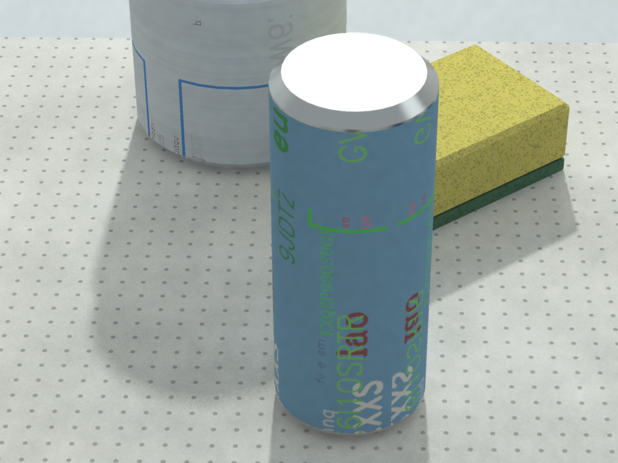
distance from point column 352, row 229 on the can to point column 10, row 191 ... 22.1 cm
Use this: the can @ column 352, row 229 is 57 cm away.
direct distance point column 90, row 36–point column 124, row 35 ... 3.8 cm
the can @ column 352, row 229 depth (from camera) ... 57 cm
